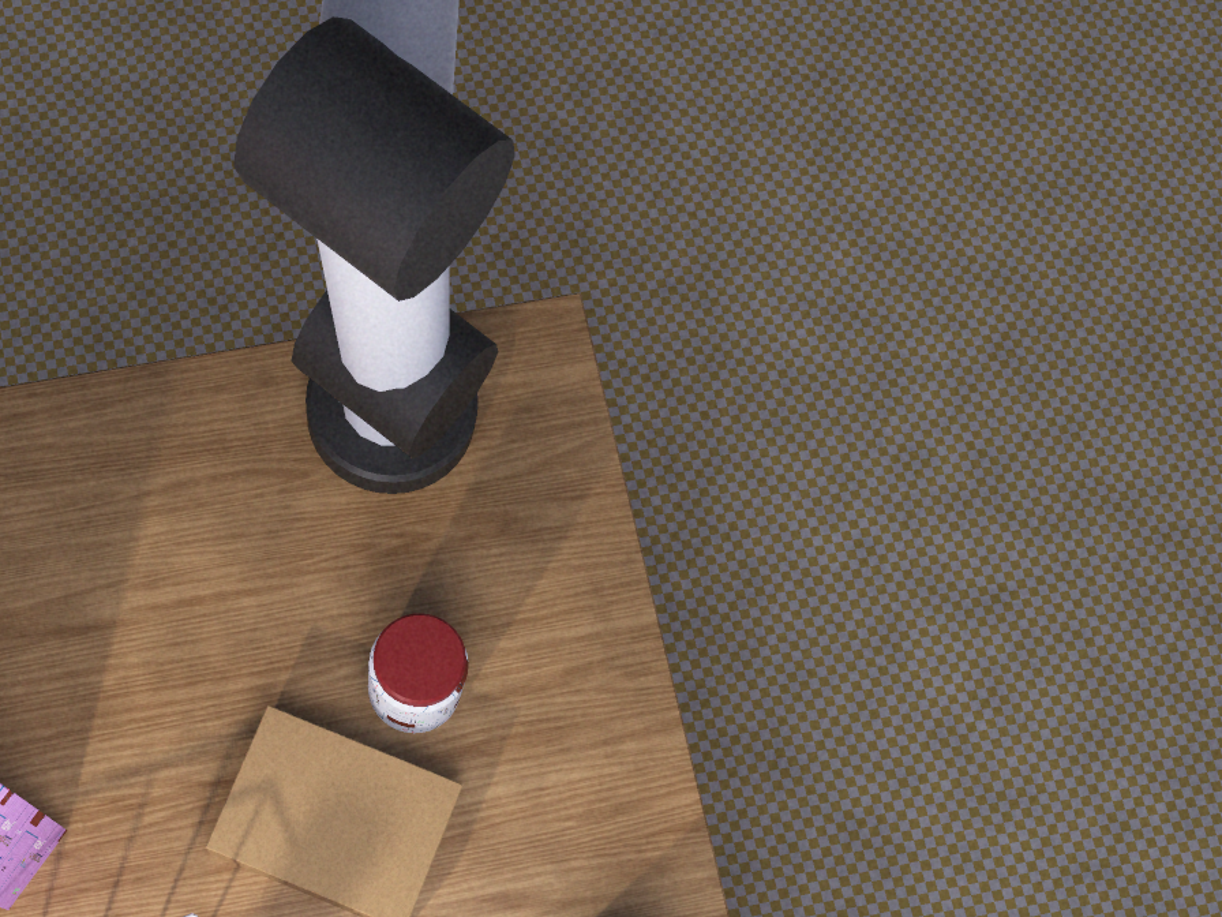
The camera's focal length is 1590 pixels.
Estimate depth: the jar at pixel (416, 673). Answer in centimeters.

Around 109.2 cm.

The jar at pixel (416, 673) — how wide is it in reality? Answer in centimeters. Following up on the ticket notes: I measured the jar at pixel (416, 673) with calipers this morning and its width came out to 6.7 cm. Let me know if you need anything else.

6.7 cm.

